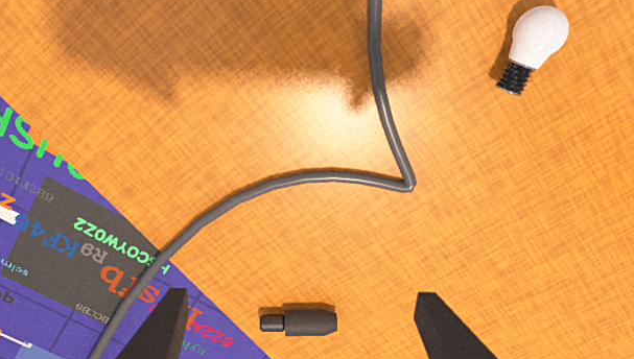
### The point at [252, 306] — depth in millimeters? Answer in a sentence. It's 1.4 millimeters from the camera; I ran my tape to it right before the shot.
About 263 millimeters, going by the photo. Is 1.4 millimeters a typo?

